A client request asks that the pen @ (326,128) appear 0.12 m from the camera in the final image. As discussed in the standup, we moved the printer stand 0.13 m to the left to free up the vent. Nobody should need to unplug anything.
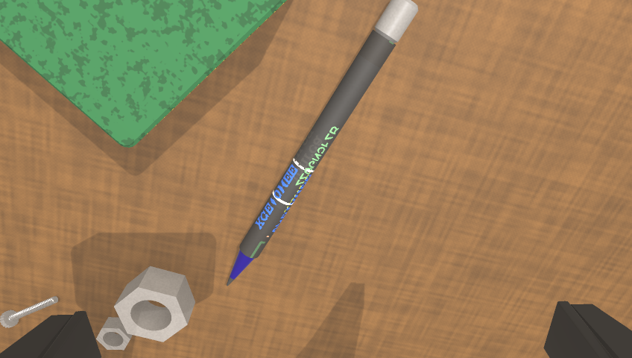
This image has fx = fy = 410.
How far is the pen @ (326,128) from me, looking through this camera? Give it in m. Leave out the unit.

0.139

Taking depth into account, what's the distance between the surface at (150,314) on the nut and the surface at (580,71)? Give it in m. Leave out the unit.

0.19

